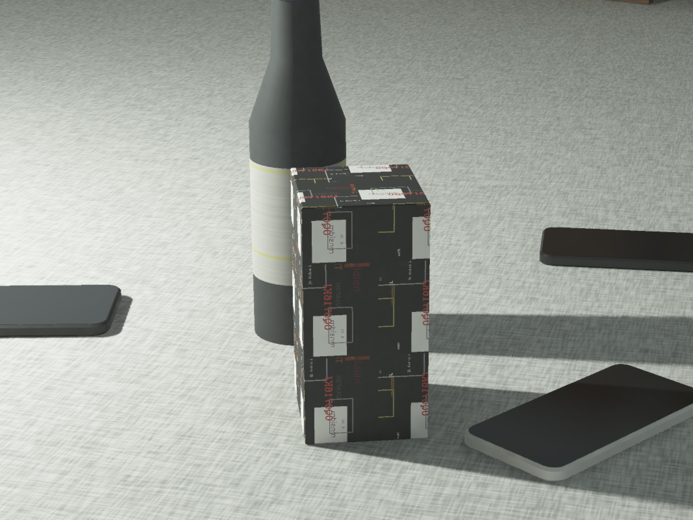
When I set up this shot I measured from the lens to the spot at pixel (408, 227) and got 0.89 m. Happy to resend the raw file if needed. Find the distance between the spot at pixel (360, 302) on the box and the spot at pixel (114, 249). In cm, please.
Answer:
About 44.7 cm.
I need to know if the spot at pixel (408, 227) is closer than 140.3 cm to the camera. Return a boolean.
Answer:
True
